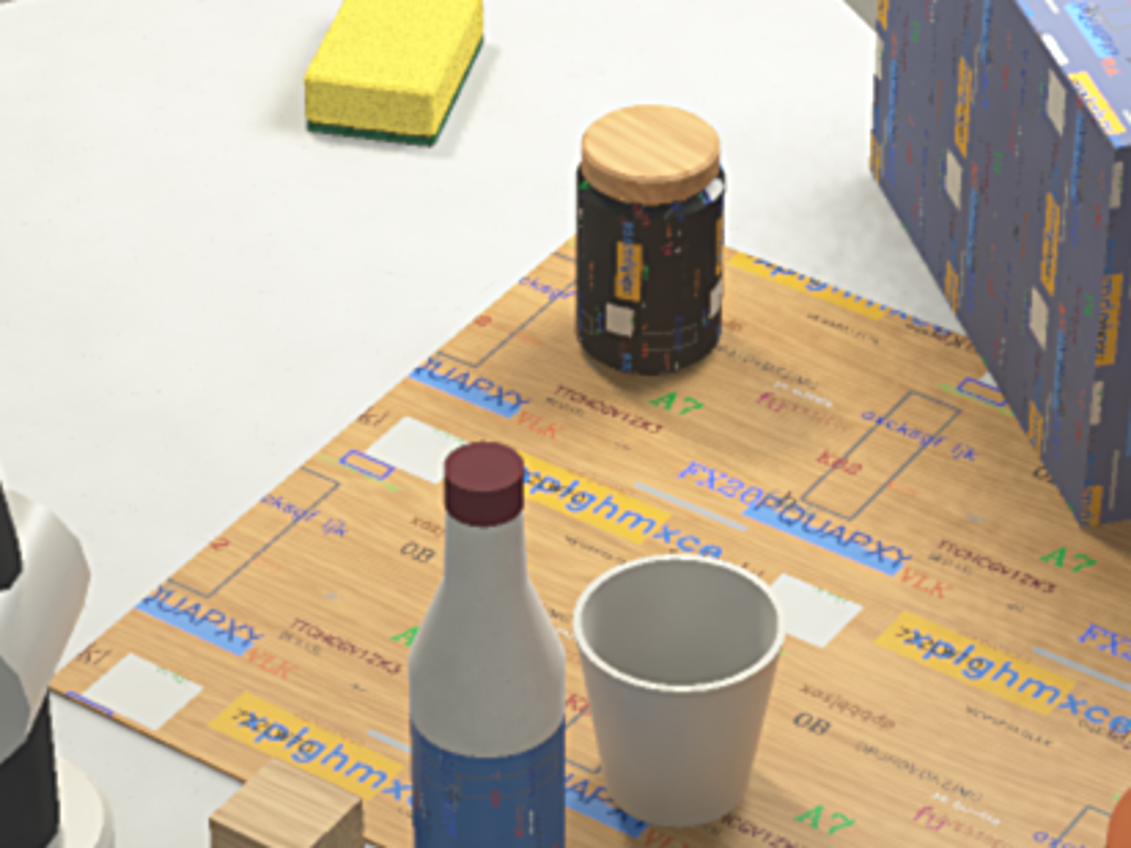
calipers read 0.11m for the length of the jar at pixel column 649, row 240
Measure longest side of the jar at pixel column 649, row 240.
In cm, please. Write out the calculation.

Actual size = 11.0 cm (given)
No estimate is needed, so the answer is 11.0 cm.
